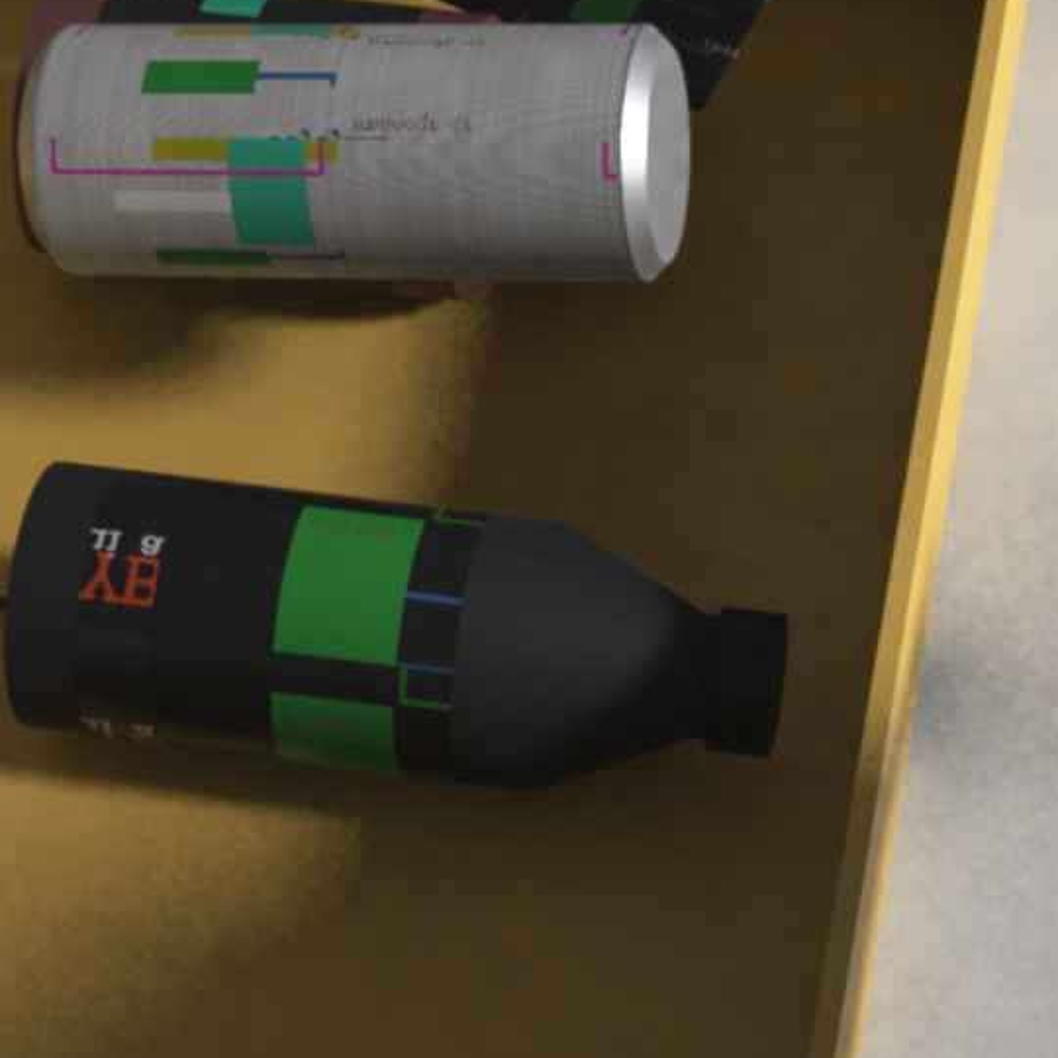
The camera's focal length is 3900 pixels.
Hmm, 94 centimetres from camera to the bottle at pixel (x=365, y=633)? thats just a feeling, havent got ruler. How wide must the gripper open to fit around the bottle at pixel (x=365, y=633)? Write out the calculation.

Depth ≈ 79.5 cm
Edge pixels: (378, 773), (412, 505)
Apparent size = √((412 - 378)² + (773 - 505)²) = 270 px
Real size = depth · apparent size / focal length = 79.5 · 270 / 3900 = 5.5 cm
